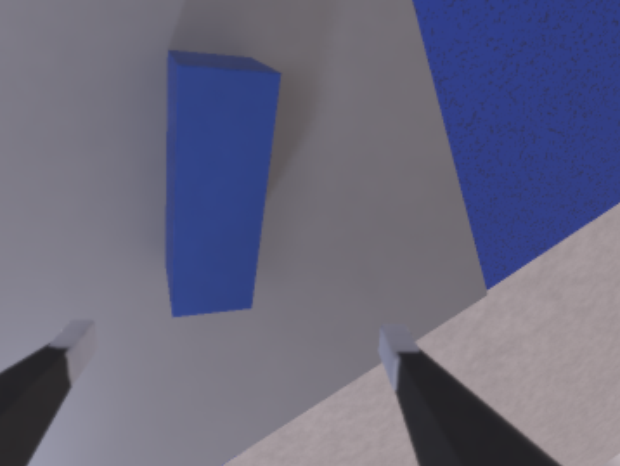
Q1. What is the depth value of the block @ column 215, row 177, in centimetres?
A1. Roughly 16.4 cm.

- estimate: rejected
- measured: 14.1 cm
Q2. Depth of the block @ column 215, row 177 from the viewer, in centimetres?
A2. 14.1 cm.

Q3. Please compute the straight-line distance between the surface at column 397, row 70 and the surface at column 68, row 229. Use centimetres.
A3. Roughly 16.8 cm.

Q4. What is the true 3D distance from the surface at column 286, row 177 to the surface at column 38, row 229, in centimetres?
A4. Roughly 11.4 cm.

